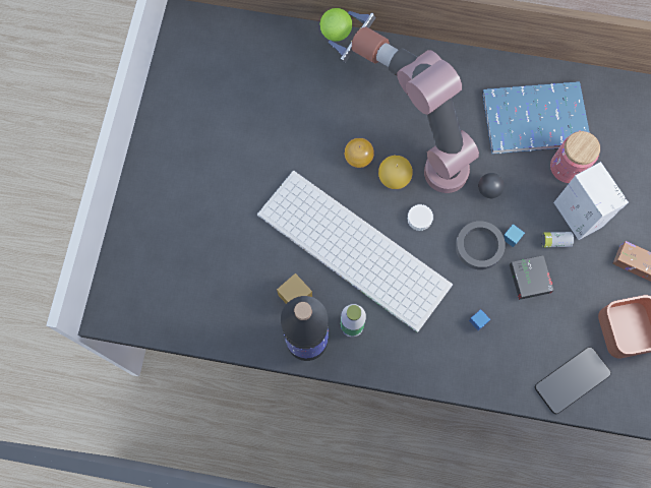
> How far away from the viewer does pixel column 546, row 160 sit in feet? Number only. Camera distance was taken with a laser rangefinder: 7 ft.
7
